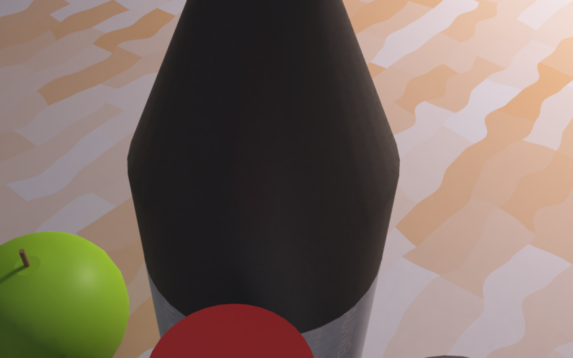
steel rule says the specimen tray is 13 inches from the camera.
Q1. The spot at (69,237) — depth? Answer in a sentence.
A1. The spot at (69,237) sits about 12.3 inches away.

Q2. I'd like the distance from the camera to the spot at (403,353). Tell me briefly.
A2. Approximately 13.6 inches.

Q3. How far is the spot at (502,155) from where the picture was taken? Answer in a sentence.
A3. That's 18.2 inches.

